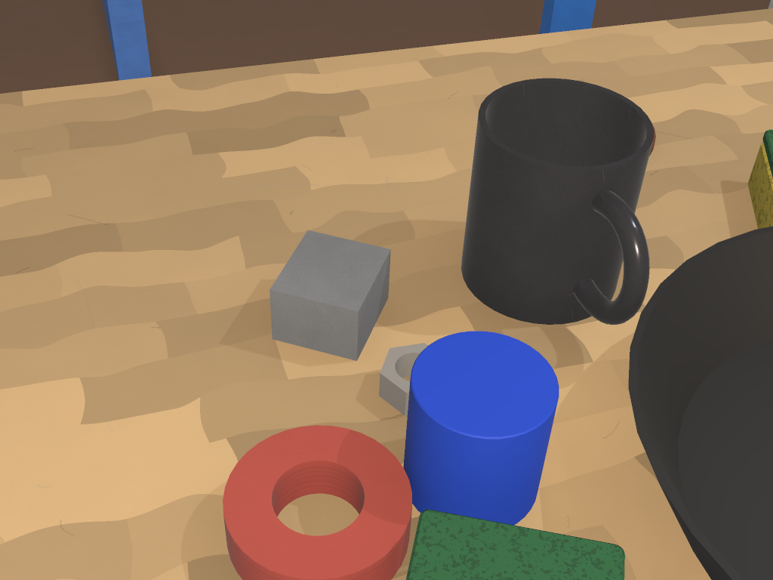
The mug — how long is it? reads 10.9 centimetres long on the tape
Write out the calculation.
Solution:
Physical size ≈ 10.9 cm (as stated)
Answer: 10.9 cm
